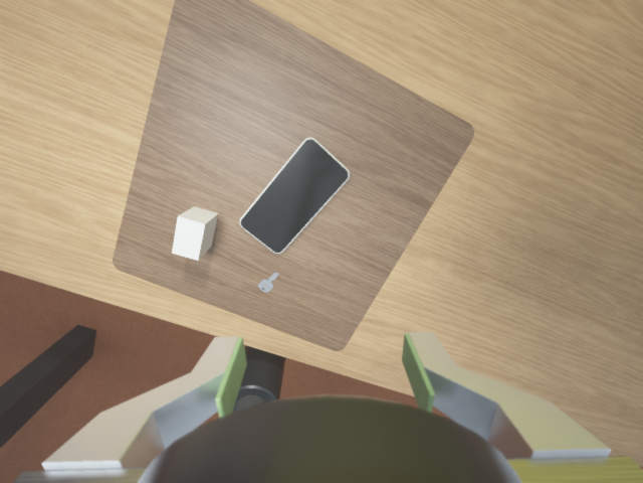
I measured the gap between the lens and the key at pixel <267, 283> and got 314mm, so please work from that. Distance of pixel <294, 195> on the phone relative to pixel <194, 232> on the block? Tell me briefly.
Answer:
From pixel <194, 232> on the block to pixel <294, 195> on the phone it is 96mm.
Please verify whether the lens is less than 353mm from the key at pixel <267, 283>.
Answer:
Yes
